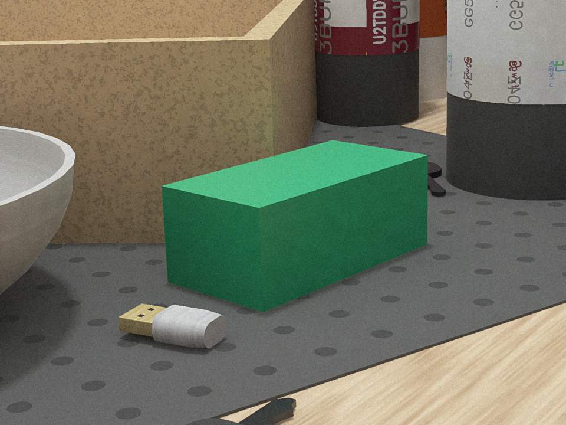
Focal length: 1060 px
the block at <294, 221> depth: 33 cm.
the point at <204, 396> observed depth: 27 cm.
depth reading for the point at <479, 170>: 45 cm.
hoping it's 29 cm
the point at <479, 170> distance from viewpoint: 45 cm.
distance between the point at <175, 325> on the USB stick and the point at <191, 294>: 4 cm.
